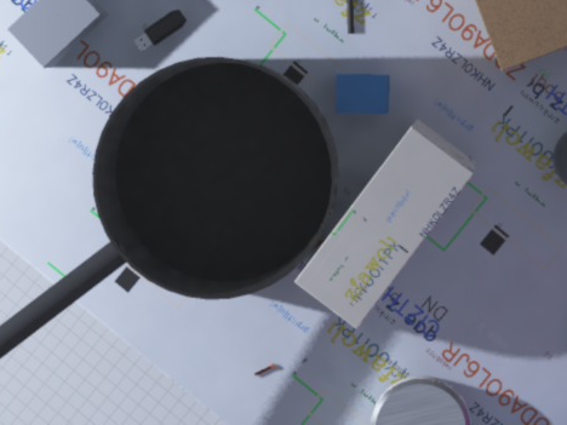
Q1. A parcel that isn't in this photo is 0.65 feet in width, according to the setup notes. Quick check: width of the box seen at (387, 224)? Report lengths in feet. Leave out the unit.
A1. 0.2

